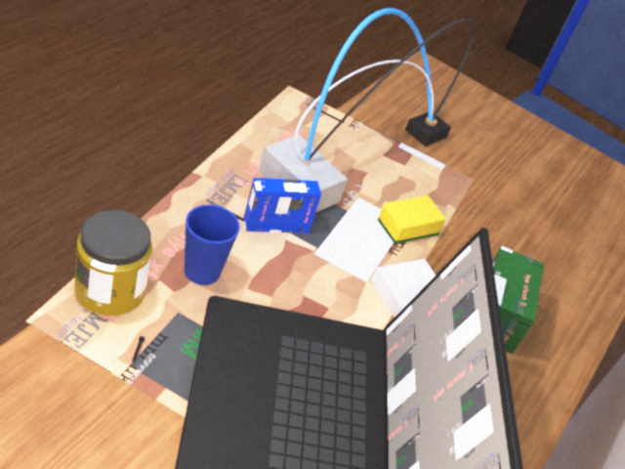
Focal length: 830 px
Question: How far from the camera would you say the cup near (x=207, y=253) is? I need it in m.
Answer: Close to 1.042 m.

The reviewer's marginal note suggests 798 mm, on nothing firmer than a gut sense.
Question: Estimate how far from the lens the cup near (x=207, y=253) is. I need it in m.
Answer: Around 1.042 m.

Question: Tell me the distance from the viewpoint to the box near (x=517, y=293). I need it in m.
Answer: Approximately 1.122 m.

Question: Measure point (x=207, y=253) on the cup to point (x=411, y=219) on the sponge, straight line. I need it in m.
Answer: Looks like 0.346 m.

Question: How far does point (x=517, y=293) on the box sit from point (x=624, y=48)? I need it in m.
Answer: That's roughly 1.483 m.

